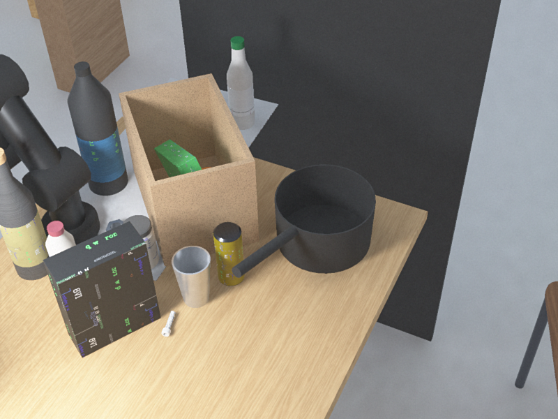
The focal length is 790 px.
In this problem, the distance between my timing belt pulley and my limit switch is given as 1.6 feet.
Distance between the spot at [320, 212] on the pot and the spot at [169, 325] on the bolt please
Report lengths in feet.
1.4 feet
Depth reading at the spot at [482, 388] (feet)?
7.8 feet
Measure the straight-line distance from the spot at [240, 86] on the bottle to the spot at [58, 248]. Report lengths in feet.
1.9 feet
